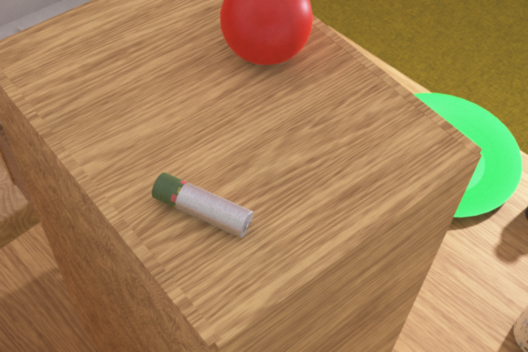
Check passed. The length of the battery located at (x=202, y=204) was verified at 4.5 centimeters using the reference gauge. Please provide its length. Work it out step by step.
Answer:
Physical span ≈ 4.5 cm (your figure)
There's nothing to calculate: the length is 4.5 cm.
